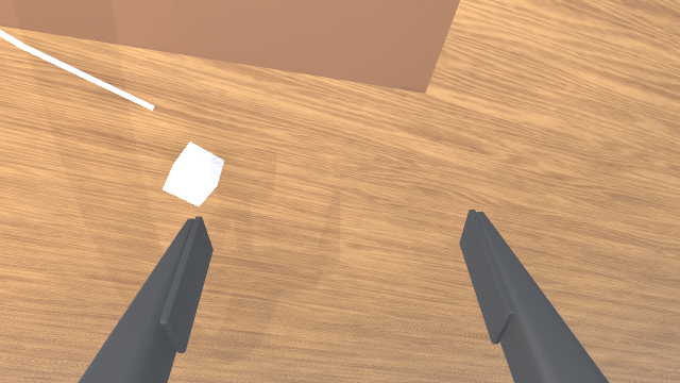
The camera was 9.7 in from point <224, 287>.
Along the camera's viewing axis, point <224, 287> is 9.7 in out.
